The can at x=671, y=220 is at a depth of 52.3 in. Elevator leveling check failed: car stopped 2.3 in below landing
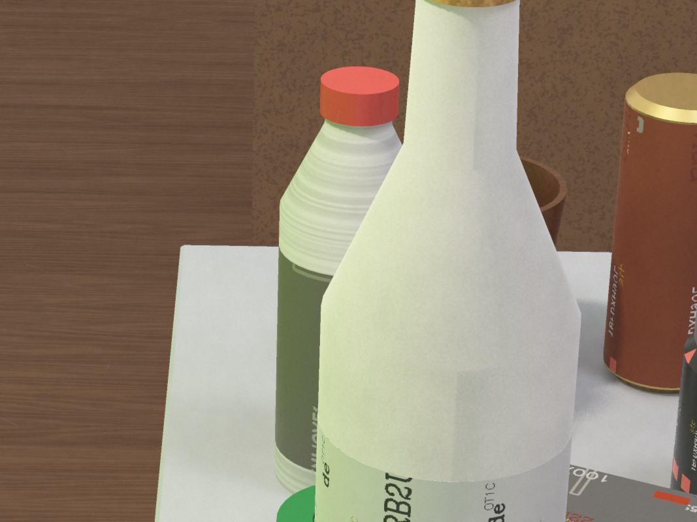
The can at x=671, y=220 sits 52.3 in from the camera.
